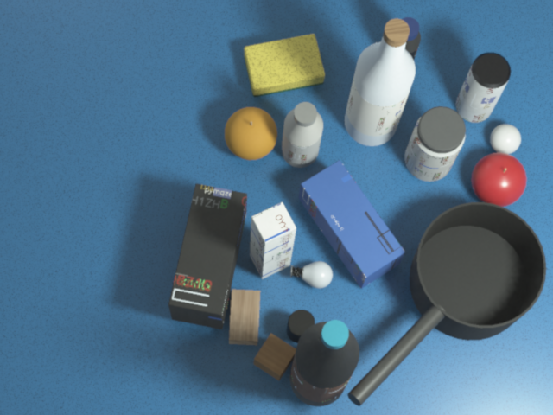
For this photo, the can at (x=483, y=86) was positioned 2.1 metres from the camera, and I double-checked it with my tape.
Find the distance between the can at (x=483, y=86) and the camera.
2.1 metres.

